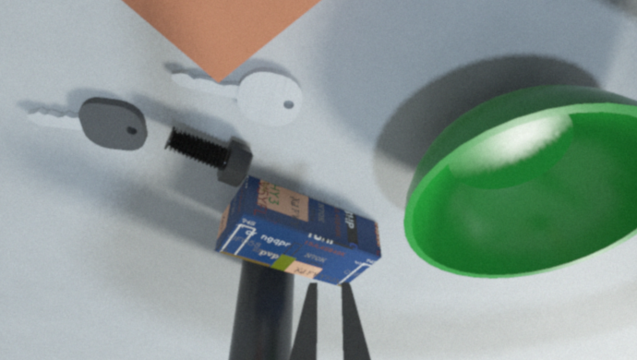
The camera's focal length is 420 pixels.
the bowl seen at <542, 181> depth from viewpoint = 18 cm
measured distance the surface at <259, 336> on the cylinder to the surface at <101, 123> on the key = 11 cm
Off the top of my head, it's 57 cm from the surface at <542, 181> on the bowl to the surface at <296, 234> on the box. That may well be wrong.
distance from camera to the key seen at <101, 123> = 16 cm
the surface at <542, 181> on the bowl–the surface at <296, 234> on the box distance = 11 cm
